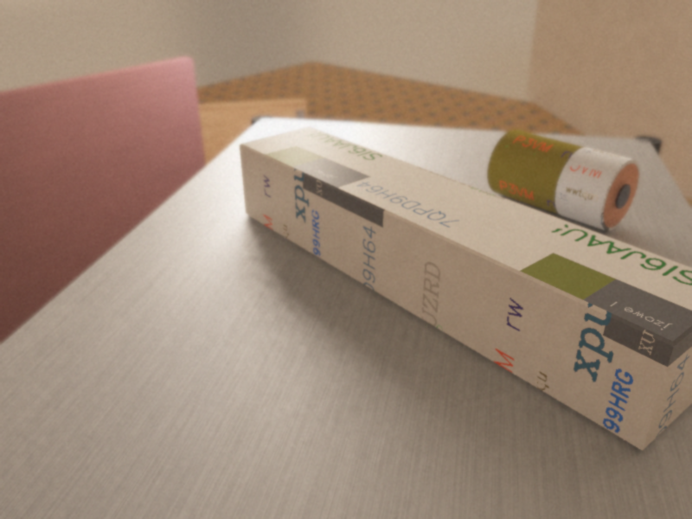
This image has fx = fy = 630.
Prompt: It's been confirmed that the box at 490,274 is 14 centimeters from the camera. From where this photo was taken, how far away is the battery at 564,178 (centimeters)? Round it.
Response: 20 centimeters.

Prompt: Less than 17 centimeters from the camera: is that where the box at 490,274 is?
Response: Yes.

